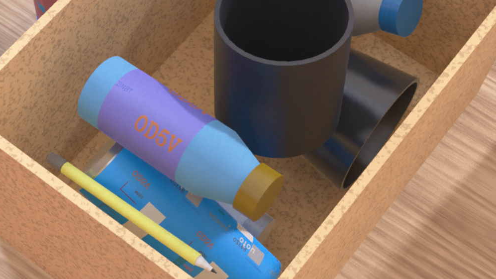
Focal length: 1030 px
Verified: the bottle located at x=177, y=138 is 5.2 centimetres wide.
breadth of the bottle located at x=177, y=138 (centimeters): 5.2
